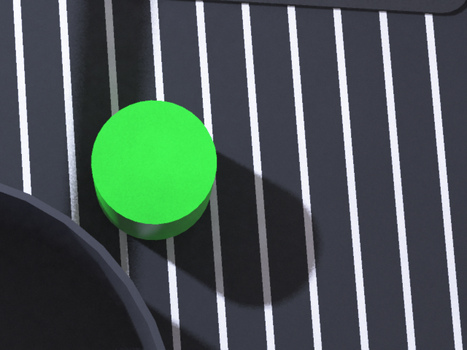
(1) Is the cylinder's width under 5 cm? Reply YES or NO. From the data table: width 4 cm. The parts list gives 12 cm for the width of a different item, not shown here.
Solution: YES
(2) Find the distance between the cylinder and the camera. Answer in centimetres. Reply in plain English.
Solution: The camera is separated from the cylinder by 60 cm.
